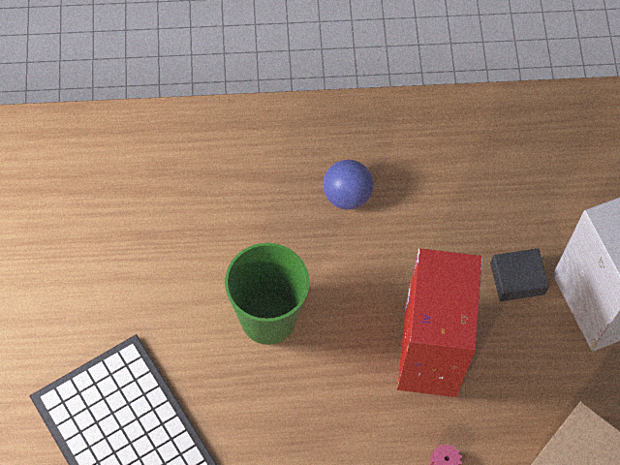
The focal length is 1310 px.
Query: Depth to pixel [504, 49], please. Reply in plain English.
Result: Approximately 2.37 m.
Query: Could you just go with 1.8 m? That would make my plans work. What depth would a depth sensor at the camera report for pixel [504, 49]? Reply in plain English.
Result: It's 2.37 m away.
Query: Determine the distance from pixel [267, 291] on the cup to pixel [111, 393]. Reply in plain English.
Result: Straight line: 0.2 m.
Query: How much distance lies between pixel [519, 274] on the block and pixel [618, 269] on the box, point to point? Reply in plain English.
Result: It's about 0.17 m.
